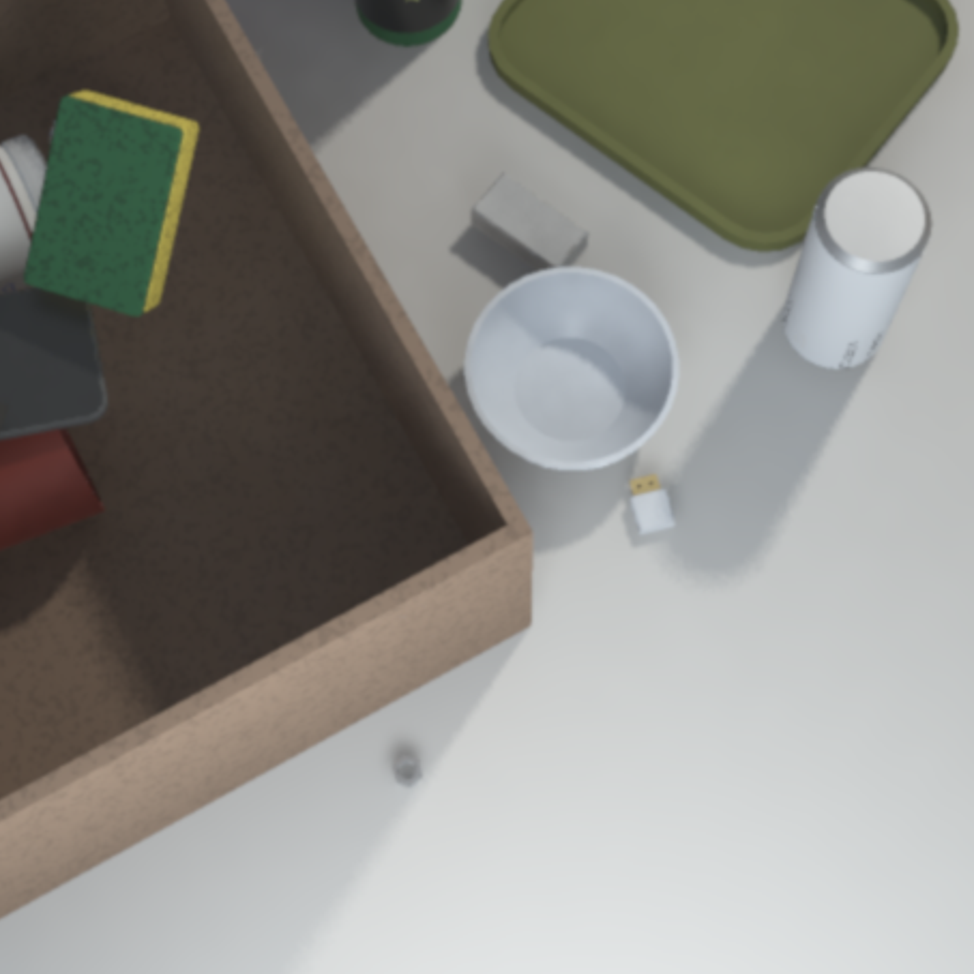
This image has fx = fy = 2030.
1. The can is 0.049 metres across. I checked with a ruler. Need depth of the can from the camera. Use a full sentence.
The can has a depth from the camera of 0.907 metres.
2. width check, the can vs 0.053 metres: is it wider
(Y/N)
N
